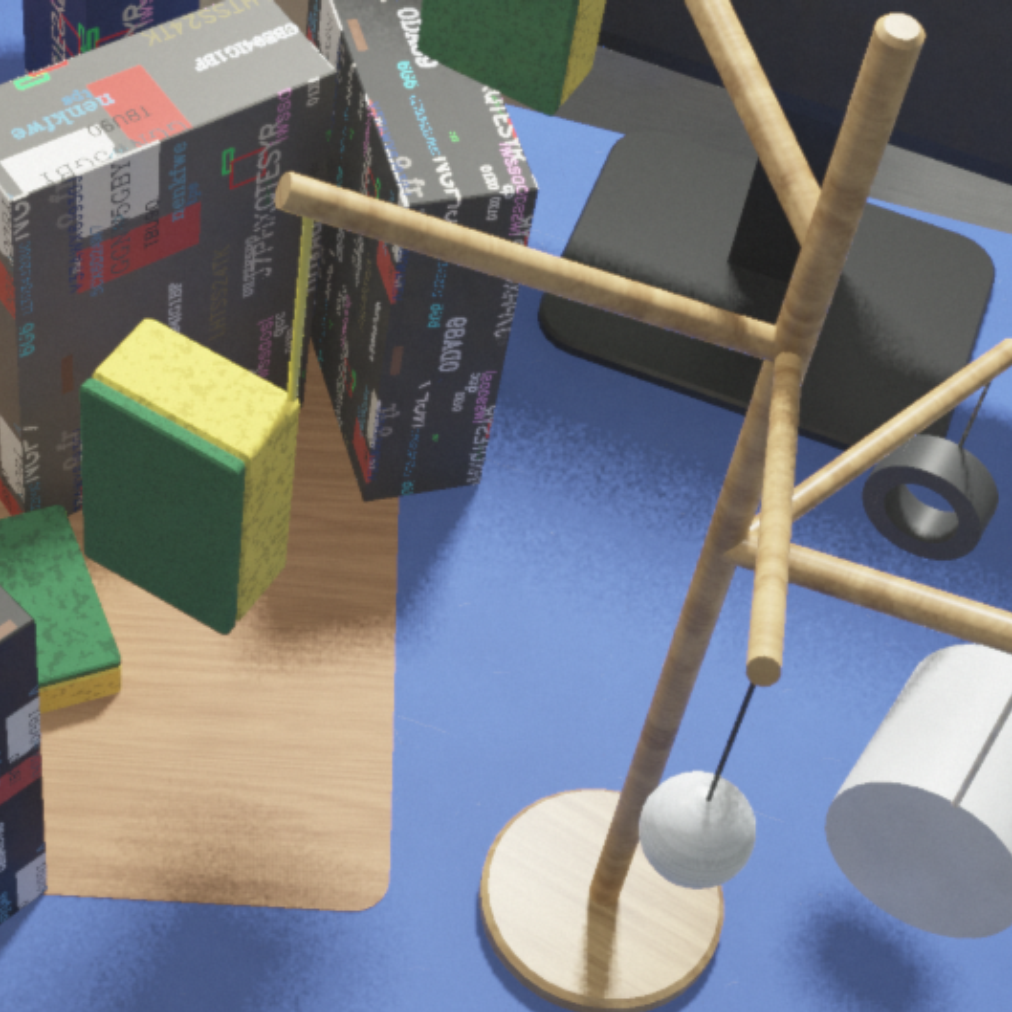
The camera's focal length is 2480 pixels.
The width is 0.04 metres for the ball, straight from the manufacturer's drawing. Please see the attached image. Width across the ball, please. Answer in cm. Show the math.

Actual size = 4.0 cm (from the question)
No estimate is needed, so the answer is 4.0 cm.
